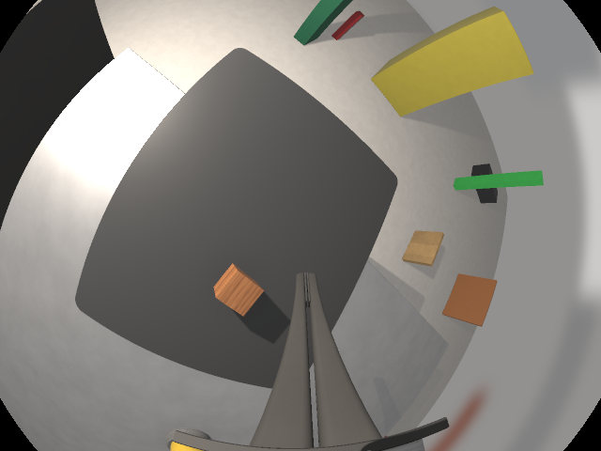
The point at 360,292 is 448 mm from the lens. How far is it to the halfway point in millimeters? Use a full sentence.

Going by the figure you gave, it's 224 mm.

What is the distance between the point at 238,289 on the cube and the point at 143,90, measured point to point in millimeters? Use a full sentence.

The segment joining the point at 238,289 on the cube and the point at 143,90 has a length of 365 mm.

